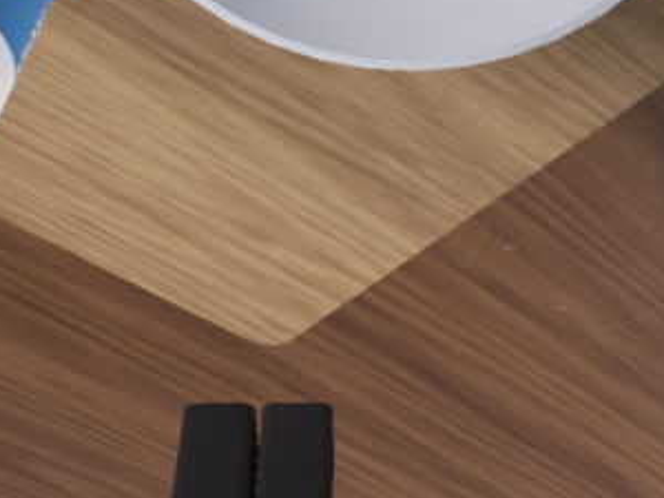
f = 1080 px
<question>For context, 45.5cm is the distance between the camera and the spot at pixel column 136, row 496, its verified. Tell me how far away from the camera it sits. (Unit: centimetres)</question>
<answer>Using the given value, 45.5cm.</answer>
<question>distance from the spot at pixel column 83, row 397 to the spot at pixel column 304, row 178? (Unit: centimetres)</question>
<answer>Straight line: 15.3cm.</answer>
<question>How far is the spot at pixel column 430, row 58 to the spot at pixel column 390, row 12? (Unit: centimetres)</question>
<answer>Straight line: 1.3cm.</answer>
